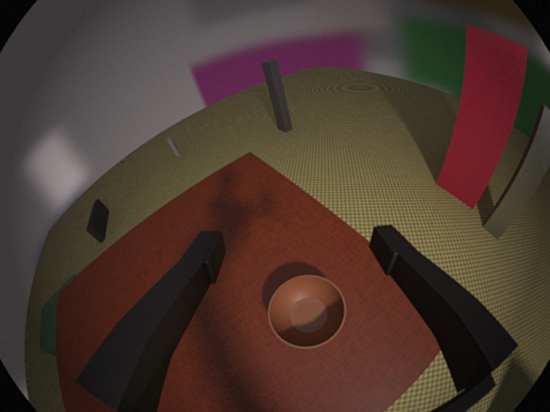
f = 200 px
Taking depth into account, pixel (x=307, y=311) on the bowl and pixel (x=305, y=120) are 223 cm apart.
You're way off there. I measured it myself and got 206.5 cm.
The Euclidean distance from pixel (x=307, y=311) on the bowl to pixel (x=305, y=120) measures 206.5 cm.
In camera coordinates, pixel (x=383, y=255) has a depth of 7.5 cm.
